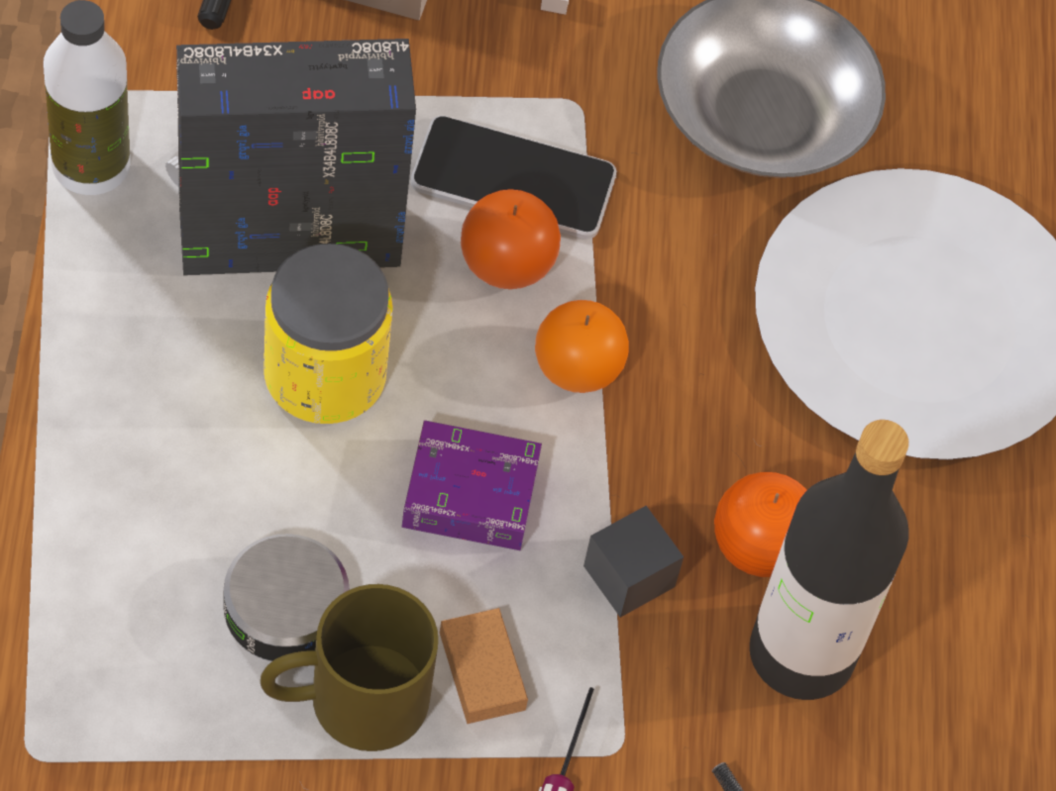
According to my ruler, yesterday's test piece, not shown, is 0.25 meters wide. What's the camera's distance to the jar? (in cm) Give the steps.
Physical size ≈ 8.6 cm
Opposite edges: (264, 331), (389, 336)
Size in pixels = sqrt((389 - 264)^2 + (336 - 331)^2) = 125 px
Focal length ≈ 3030 px
Distance from the camera = focal length * physical size / size in pixels = 3030 * 8.6 / 125 = 208.5 cm
